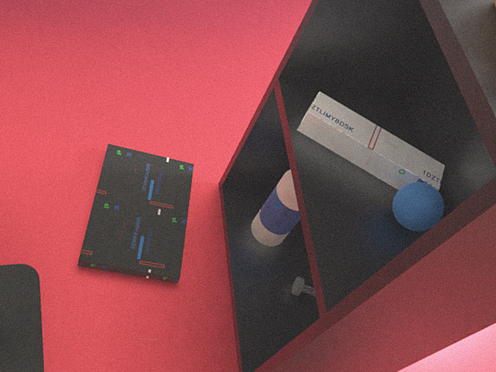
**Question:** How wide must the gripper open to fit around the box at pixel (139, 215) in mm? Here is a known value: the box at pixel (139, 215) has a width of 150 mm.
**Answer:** 150 mm.

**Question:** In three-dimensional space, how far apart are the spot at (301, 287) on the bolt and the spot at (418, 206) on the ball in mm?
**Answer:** 293 mm.

